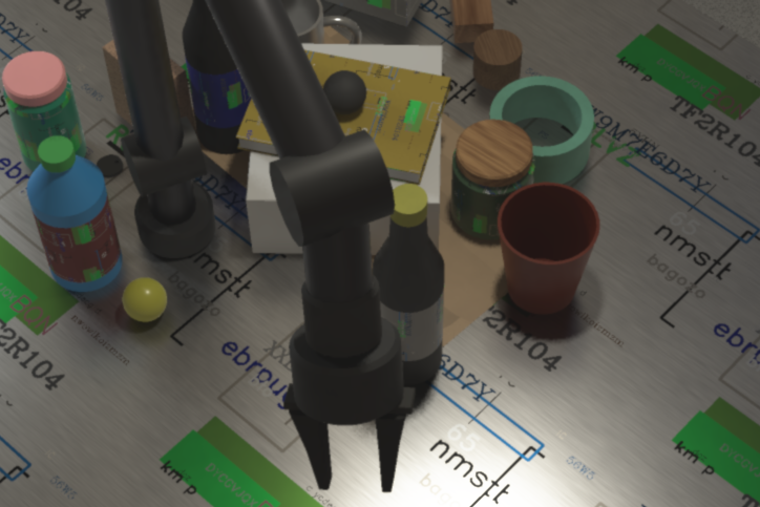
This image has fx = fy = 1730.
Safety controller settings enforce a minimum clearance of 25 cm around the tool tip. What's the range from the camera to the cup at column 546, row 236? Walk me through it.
True span ≈ 8.8 cm
Opposite edges: (497, 228), (586, 264)
Apparent span = √((586 - 497)² + (264 - 228)²) = 96 px
Depth = focal length · true span / apparent span = 1730 · 8.8 / 96 = 158.6 cm
